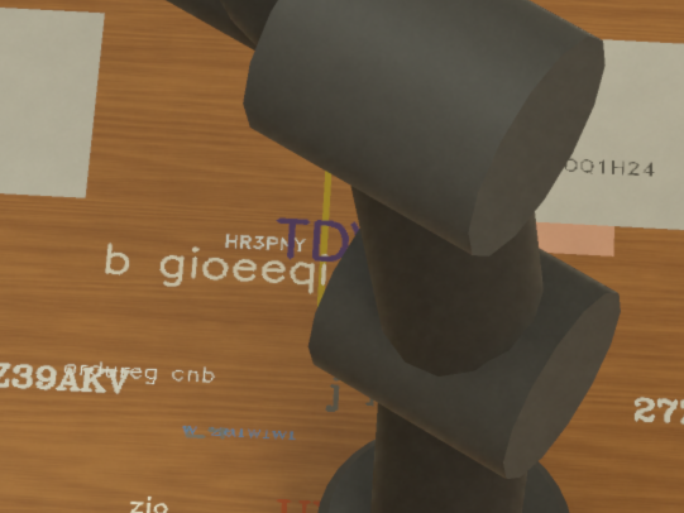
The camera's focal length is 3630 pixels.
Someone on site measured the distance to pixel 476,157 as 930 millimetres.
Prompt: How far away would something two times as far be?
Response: 1860 millimetres

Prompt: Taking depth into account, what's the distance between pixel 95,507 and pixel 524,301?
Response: Approximately 250 millimetres

